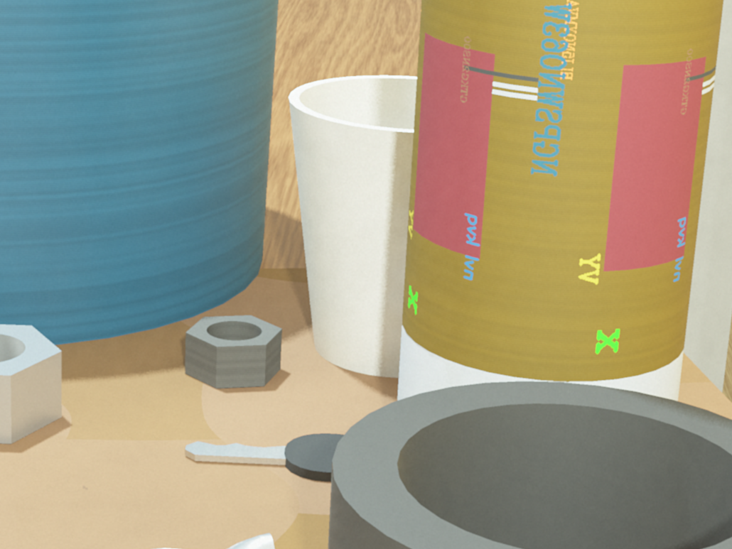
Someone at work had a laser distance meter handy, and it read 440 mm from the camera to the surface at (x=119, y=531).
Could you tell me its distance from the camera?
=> 440 mm
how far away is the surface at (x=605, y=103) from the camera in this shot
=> 420 mm
